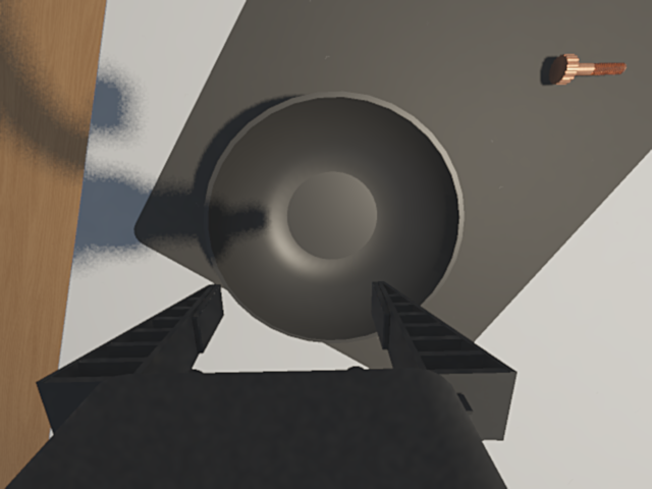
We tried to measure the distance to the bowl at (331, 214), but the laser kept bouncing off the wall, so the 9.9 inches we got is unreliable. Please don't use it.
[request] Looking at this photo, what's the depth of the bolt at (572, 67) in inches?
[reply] 8.8 inches
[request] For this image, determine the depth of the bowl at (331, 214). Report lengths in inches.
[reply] 10.5 inches
